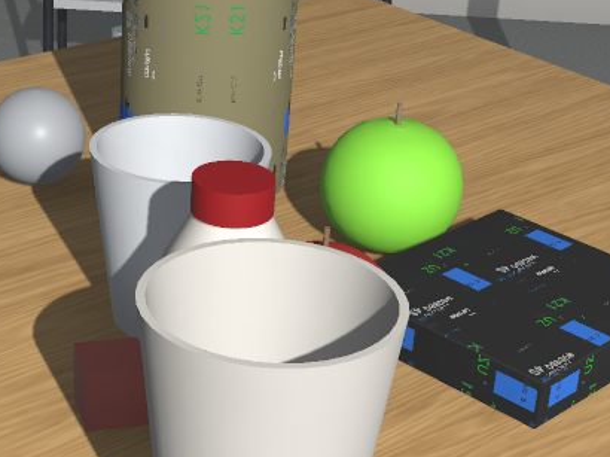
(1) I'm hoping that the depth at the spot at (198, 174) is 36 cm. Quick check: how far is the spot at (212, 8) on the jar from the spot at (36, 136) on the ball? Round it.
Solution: 11 cm
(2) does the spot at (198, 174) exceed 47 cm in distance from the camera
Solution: yep
